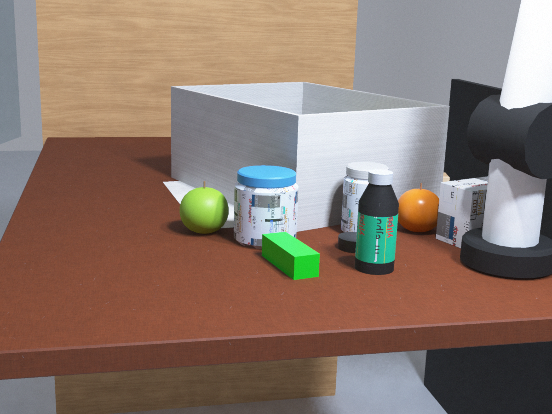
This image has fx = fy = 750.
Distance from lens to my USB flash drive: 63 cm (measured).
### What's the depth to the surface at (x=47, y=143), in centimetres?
approx. 169.5 cm

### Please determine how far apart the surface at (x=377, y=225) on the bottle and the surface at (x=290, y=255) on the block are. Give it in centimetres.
approx. 11.1 cm

